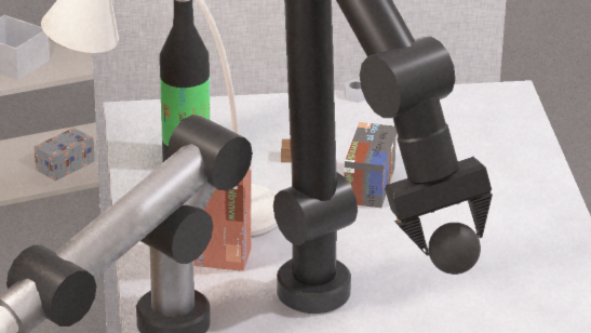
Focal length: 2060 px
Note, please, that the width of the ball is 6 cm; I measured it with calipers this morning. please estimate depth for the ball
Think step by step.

True size ≈ 6.0 cm, as given
Endpoints: (428, 248), (480, 248)
Size in the image = 480 - 428 = 52 px
Depth = focal length · true size / size in the image = 2060 · 6.0 / 52 = 237.7 cm
